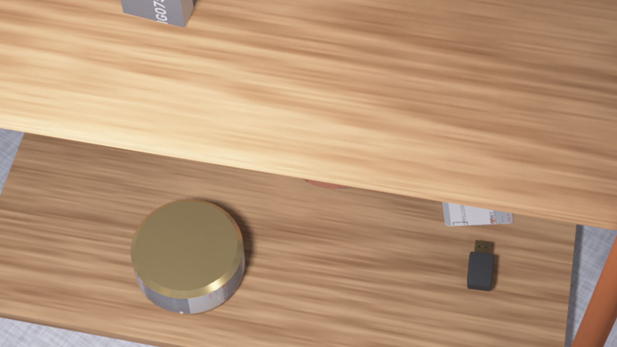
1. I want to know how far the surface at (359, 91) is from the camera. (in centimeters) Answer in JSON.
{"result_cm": 71.7}
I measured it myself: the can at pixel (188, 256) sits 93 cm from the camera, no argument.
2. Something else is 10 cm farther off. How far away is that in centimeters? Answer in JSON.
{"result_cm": 103}
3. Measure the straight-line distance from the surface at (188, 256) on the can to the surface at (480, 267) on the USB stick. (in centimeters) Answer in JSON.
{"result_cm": 22.3}
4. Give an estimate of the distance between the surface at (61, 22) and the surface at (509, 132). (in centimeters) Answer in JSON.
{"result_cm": 27.2}
